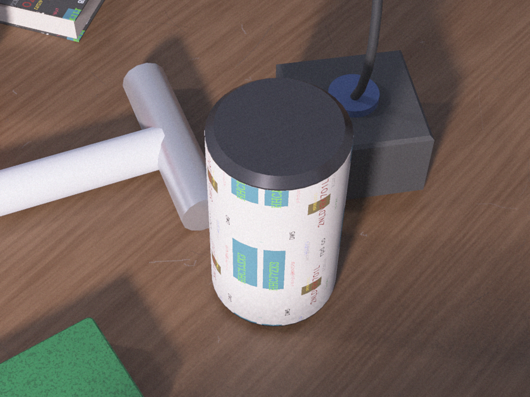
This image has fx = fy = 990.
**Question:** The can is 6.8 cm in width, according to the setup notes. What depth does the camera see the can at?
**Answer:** approx. 45.2 cm

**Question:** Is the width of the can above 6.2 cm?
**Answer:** yes

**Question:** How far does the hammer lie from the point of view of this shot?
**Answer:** approx. 59 cm

